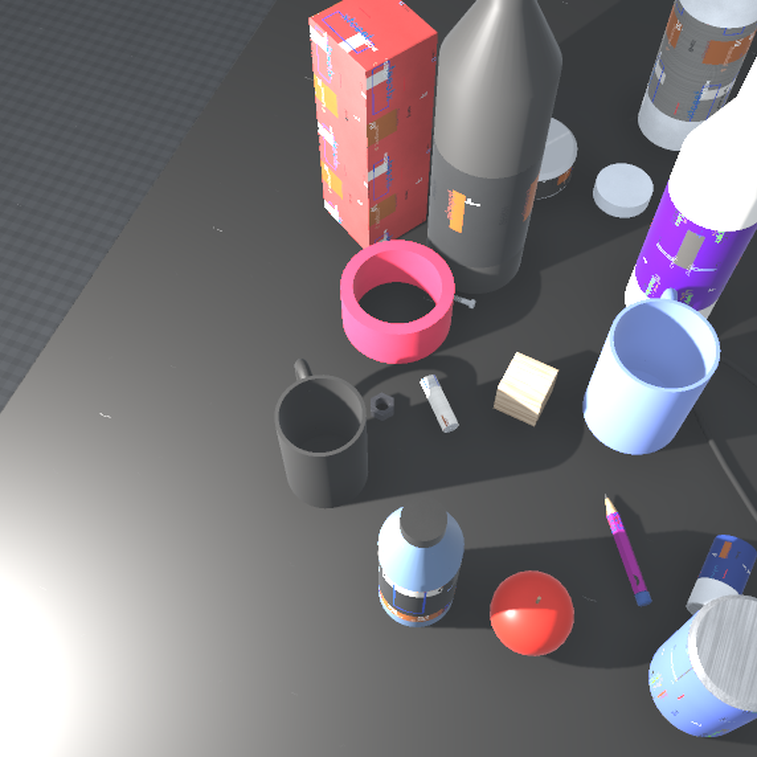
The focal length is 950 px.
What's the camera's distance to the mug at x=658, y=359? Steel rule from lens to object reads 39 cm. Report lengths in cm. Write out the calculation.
Distance from the camera ≈ 39.0 cm (from the question)
No estimate is needed, so the answer is 39.0 cm.
